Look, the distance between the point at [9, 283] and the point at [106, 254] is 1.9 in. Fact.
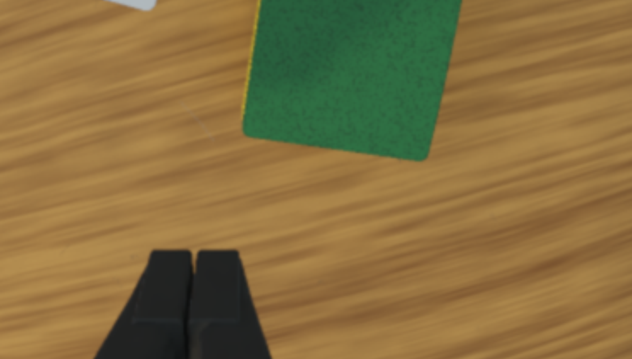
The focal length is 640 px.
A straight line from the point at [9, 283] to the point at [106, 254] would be 1.9 in long.
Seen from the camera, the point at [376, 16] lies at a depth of 7.8 in.
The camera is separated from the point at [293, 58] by 7.9 in.
